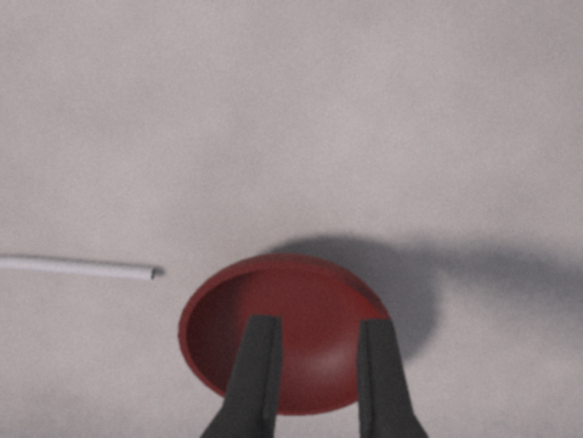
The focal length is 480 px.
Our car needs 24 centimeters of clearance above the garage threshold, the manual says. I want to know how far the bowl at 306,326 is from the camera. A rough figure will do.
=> 20 centimeters
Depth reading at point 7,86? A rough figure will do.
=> 16 centimeters
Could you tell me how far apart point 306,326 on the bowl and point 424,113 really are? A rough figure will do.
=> 10 centimeters
